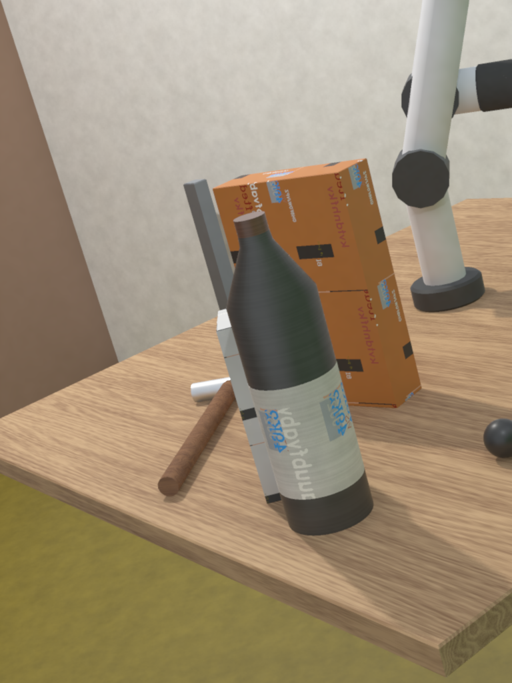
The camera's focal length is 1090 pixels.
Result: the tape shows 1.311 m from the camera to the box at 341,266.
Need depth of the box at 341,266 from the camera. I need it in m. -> You said it's 1.311 m.
